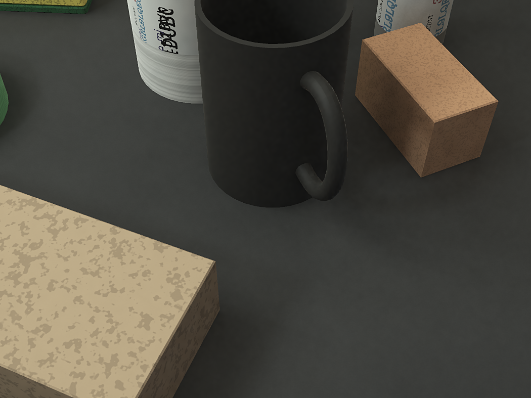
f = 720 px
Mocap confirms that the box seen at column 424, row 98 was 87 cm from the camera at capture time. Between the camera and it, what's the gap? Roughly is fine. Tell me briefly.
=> The camera sees the box seen at column 424, row 98 at a depth of 87 cm.
